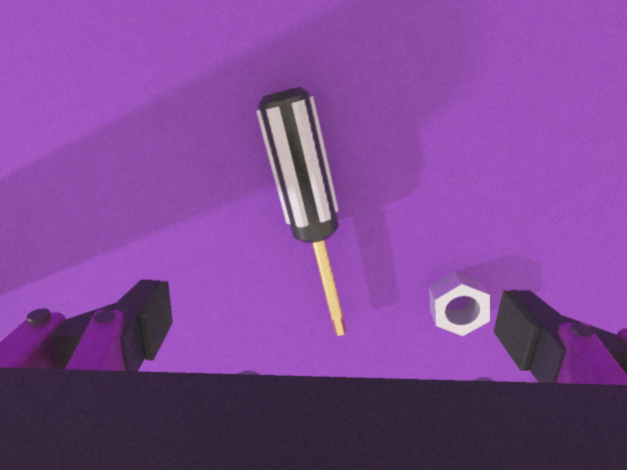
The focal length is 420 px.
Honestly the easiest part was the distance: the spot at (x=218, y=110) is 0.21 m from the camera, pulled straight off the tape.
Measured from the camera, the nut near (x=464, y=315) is 0.24 m away.
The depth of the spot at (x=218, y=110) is 0.21 m.
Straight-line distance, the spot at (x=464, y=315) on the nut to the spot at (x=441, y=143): 0.1 m.
